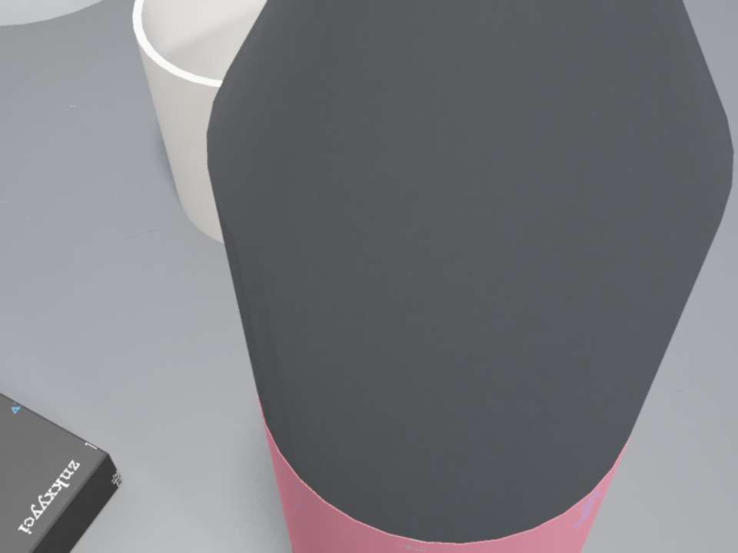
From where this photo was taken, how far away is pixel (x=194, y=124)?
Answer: ~39 cm
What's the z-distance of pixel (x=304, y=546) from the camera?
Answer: ~26 cm
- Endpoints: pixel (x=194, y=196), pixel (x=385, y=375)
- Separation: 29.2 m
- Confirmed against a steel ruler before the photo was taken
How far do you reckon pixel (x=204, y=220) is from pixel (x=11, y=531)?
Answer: ~15.6 cm
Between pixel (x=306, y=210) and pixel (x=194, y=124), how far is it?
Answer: ~25.5 cm
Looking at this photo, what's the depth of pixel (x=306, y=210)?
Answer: ~14.7 cm
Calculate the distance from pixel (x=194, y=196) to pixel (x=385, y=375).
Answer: It looks closer to 29.2 cm, so I'd double-check that 29.2 m.
